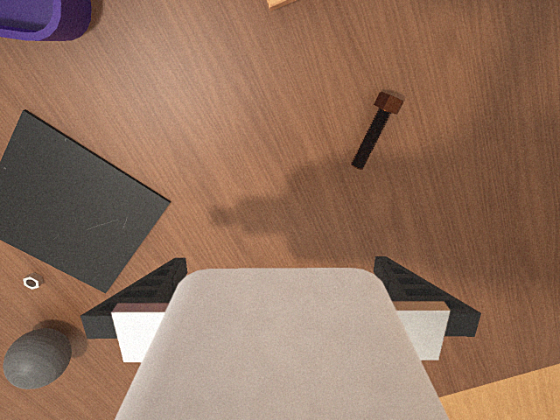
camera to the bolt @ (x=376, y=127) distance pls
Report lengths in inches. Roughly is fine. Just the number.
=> 7
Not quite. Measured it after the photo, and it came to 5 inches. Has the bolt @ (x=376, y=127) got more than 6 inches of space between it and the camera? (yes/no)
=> No
